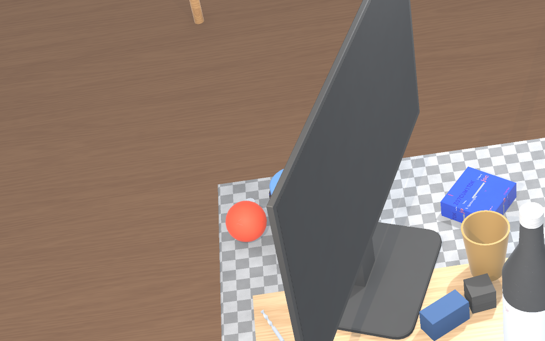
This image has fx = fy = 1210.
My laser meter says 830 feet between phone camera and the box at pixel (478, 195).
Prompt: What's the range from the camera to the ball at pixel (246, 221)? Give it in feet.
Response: Approximately 6.3 feet

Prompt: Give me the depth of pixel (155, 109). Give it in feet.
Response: Approximately 10.6 feet

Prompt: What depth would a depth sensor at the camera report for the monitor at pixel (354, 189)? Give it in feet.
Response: Approximately 5.5 feet

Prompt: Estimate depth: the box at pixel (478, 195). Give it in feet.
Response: I think there's been a mix-up: it looks like 6.3 feet, not 830 feet.

